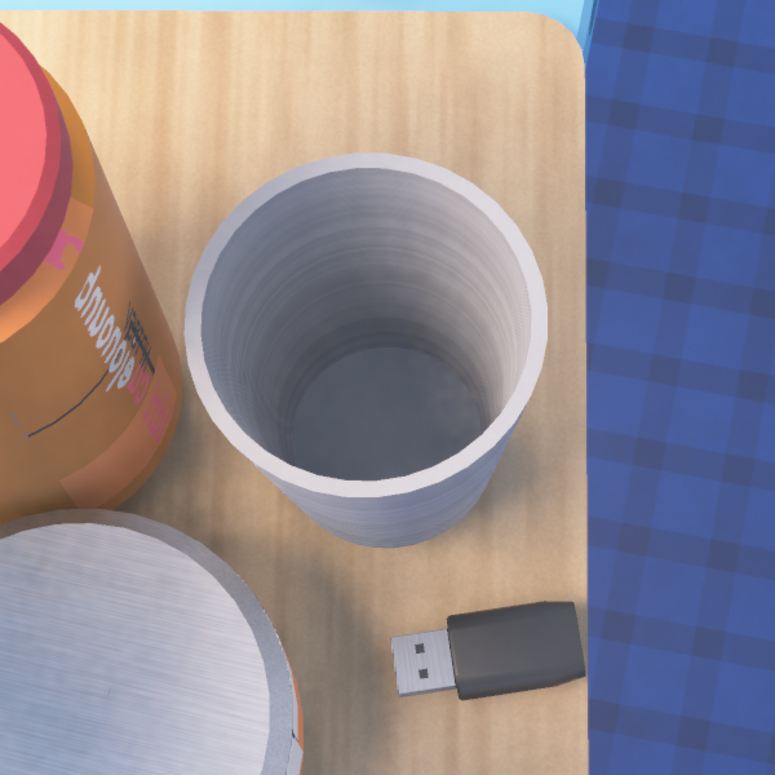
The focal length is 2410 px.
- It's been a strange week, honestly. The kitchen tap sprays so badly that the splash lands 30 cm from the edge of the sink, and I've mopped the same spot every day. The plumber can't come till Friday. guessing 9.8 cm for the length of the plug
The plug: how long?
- ~3.8 cm
